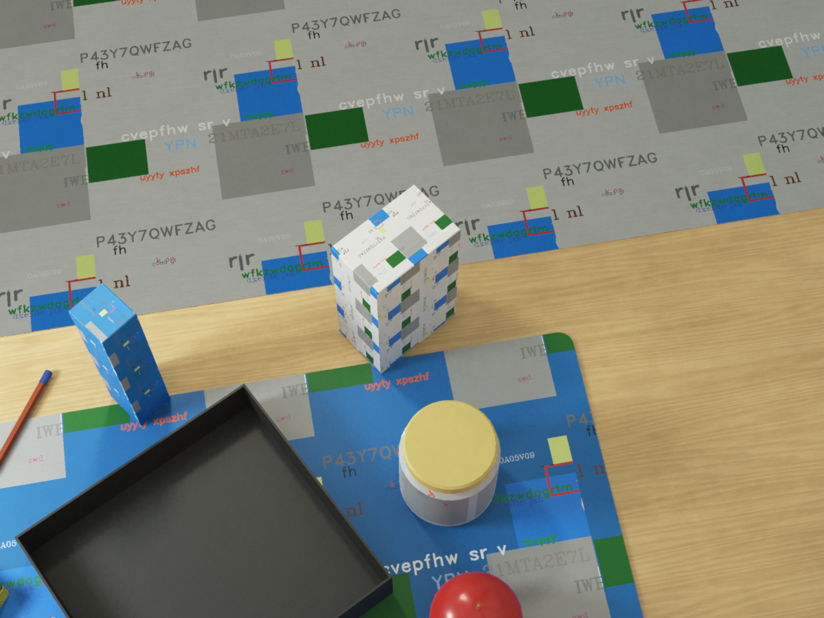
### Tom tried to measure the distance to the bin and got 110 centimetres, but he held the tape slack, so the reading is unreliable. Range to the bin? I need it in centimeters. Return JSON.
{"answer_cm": 124.3}

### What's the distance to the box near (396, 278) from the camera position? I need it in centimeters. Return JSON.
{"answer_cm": 117.1}

